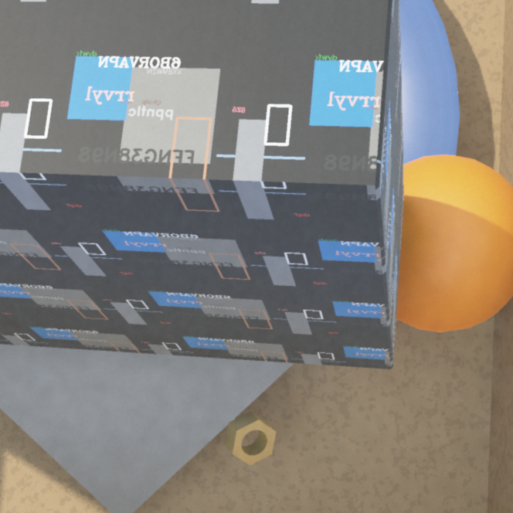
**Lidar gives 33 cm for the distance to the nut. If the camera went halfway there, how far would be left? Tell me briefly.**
Going by the figure you gave, it's 16.5 cm.

